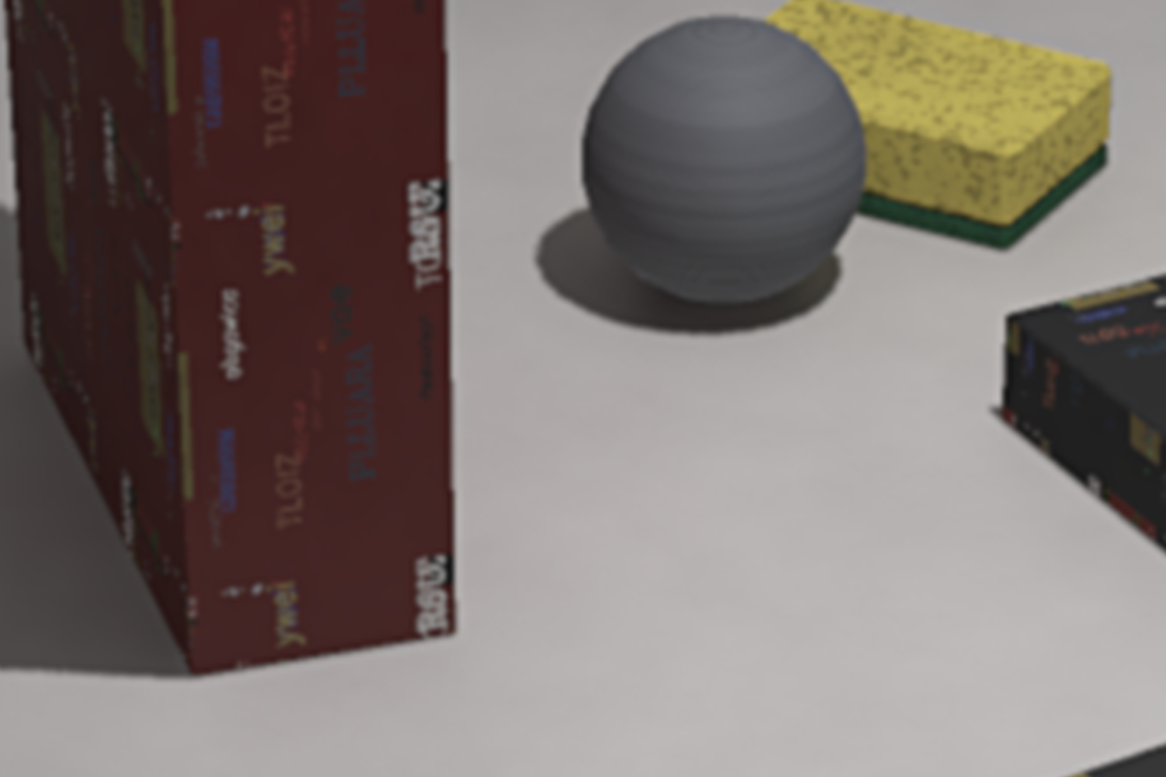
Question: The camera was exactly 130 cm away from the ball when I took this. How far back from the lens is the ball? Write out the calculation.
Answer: Depth ≈ 130.0 cm (from the question)
There's nothing to calculate: the depth is 130.0 cm.
